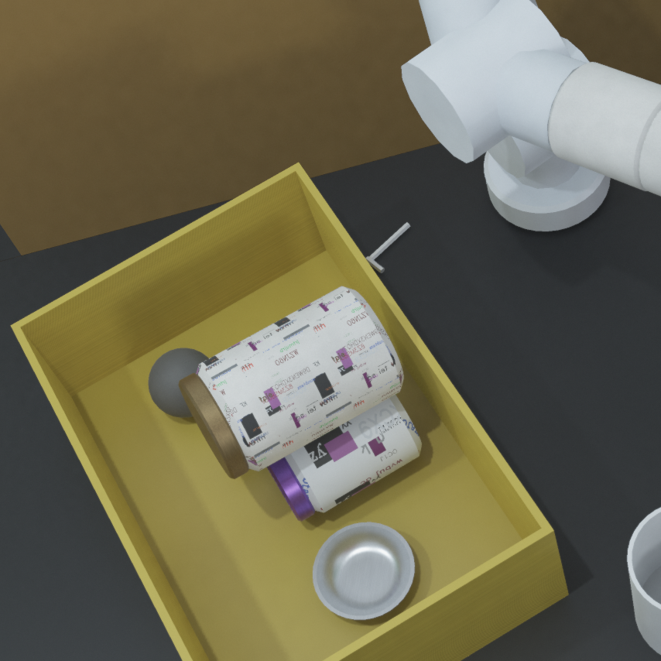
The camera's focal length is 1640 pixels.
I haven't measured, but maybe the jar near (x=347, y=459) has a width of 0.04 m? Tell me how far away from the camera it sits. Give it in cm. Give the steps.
Actual size ~ 5.4 cm
Edge pixels: (331, 430), (364, 489)
Size in pixels = sqrt((364 - 331)**2 + (489 - 430)**2) = 68 px
Depth = focal length * actual size / size in pixels = 1640 * 5.4 / 68 = 130.2 cm
